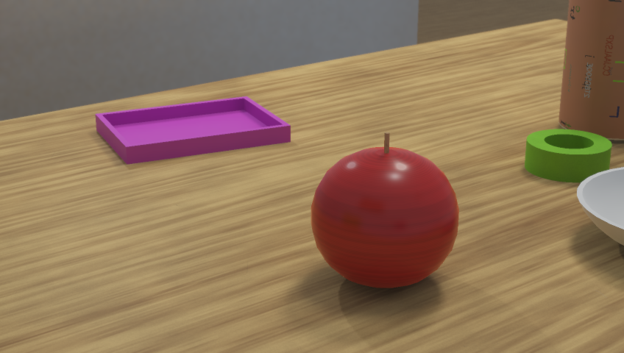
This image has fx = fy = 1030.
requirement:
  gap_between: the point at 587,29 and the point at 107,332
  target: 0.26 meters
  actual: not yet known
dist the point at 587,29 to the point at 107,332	0.417 meters
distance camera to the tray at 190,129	0.754 meters
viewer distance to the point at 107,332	0.47 meters
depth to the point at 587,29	0.718 meters
